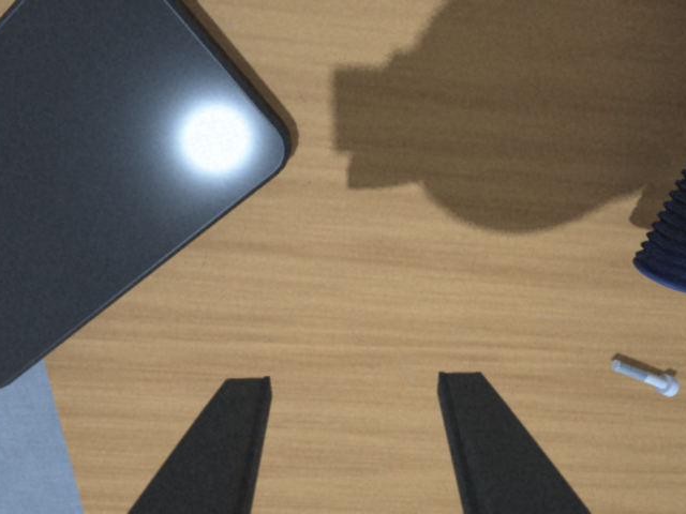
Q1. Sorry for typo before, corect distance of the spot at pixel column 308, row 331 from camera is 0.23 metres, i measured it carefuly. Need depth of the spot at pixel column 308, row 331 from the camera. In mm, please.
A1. That's 230 millimeters.

